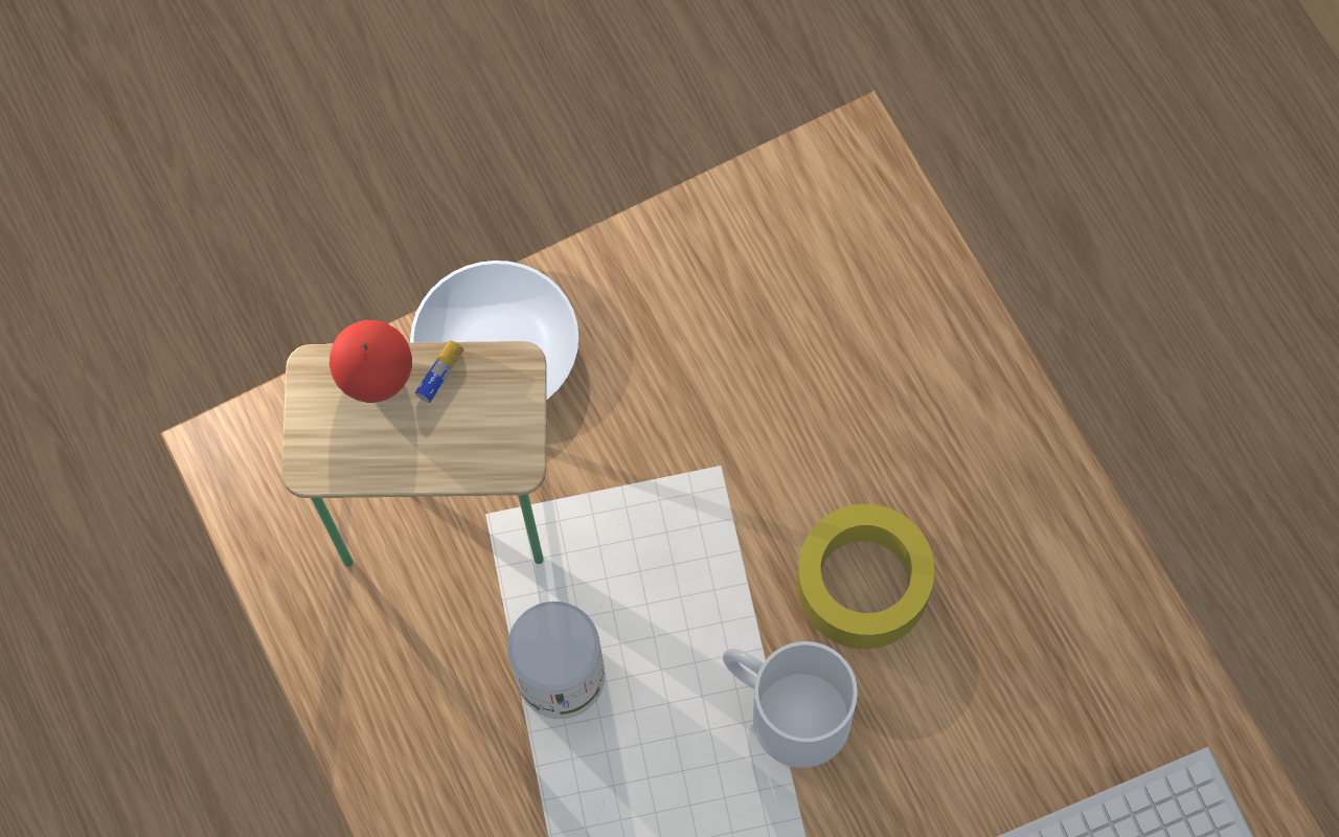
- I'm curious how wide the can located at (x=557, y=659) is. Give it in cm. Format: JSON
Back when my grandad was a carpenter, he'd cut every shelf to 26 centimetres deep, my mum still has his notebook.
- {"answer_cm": 7}
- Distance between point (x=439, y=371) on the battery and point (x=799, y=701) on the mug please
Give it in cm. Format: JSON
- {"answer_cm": 42}
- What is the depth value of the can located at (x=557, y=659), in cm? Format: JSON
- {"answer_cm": 204}
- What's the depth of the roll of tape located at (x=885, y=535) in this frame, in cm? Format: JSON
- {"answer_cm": 215}
